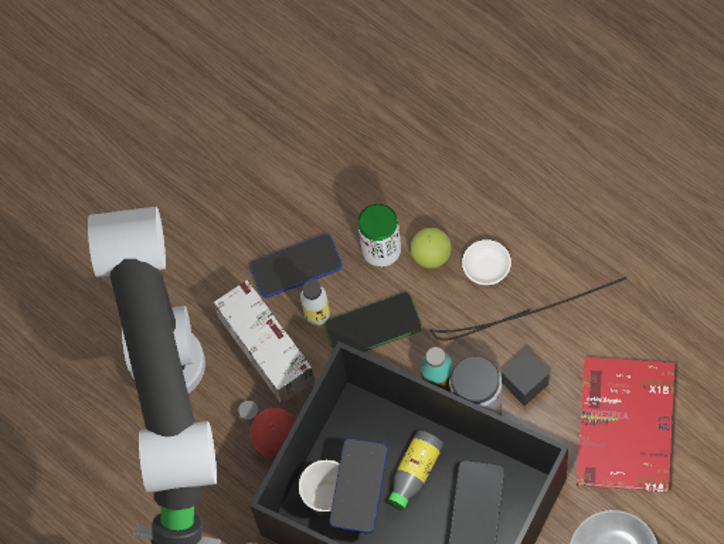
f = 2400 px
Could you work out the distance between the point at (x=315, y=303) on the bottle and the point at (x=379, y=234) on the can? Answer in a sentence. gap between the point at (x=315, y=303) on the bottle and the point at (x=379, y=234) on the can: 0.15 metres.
Measured point to point, the point at (x=315, y=303) on the bottle and the point at (x=379, y=234) on the can are 0.15 metres apart.

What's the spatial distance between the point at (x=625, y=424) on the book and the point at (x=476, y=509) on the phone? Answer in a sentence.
The segment joining the point at (x=625, y=424) on the book and the point at (x=476, y=509) on the phone has a length of 0.29 metres.

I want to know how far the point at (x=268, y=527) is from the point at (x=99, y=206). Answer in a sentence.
Going straight from the point at (x=268, y=527) to the point at (x=99, y=206) covers 0.66 metres.

